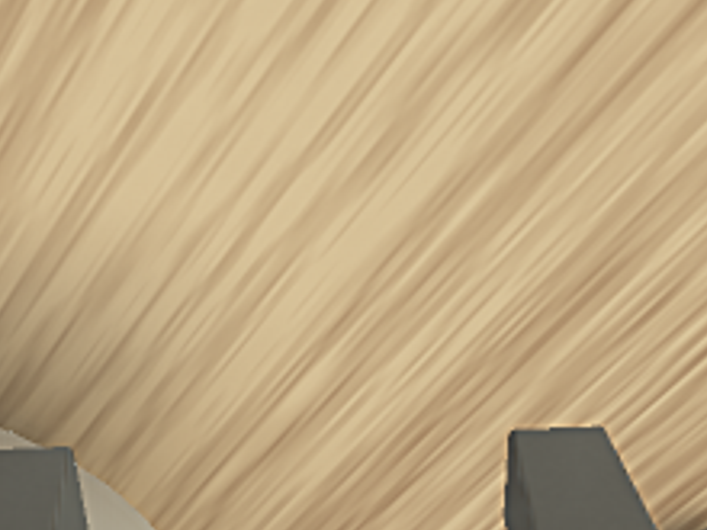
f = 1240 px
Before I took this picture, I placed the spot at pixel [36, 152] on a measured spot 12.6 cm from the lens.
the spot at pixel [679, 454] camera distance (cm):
15.2
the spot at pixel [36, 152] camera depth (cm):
12.6
